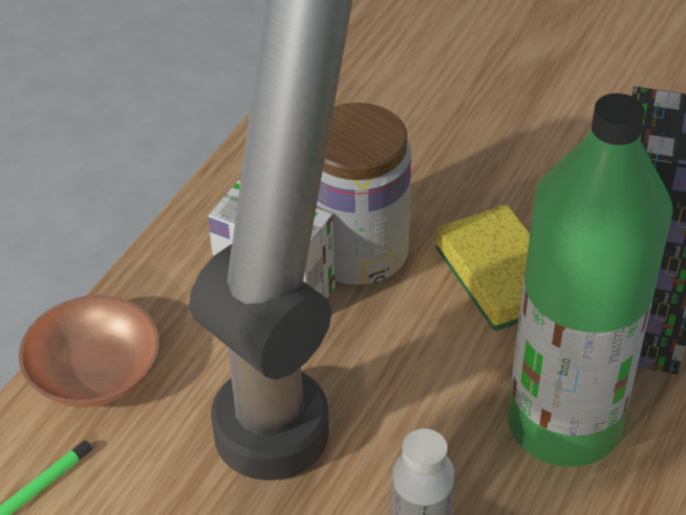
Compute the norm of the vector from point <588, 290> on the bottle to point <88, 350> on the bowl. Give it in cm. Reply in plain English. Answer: Point <588, 290> on the bottle and point <88, 350> on the bowl are 43 cm apart.
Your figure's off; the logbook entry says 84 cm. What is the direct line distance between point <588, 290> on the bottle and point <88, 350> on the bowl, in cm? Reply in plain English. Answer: The direct distance between point <588, 290> on the bottle and point <88, 350> on the bowl works out to 84 cm.
